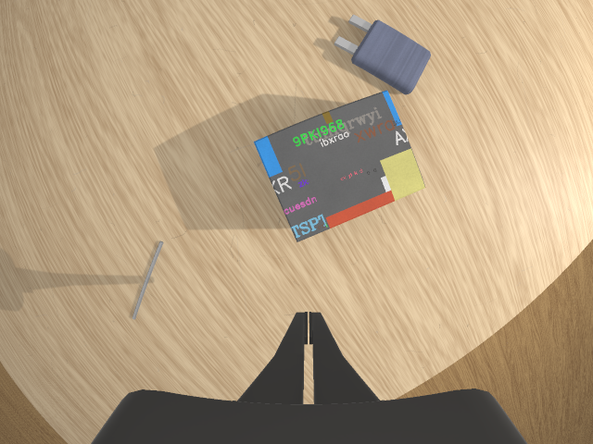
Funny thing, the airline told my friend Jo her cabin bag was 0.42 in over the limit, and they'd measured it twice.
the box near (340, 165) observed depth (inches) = 6
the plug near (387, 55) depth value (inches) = 7
